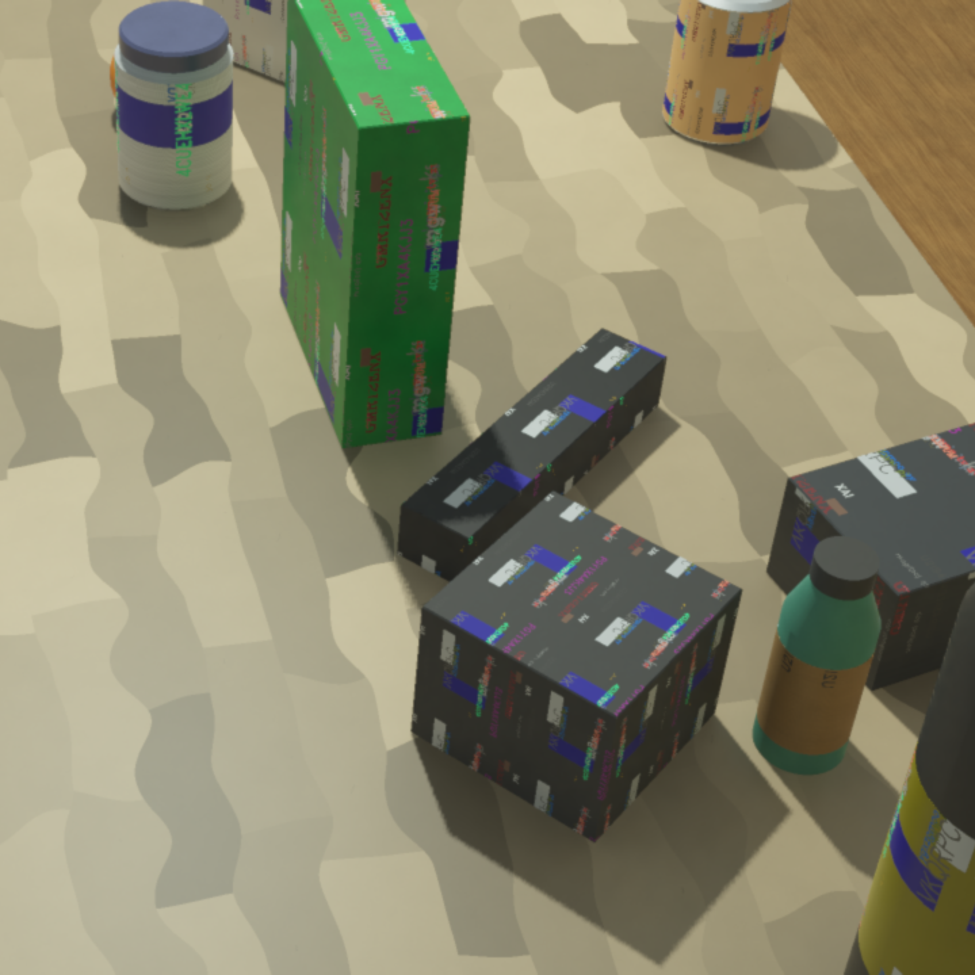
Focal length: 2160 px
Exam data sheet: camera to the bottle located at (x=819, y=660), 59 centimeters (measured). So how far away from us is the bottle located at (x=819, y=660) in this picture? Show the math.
Depth = 59.0 cm, as given
So the depth is 59.0 cm.
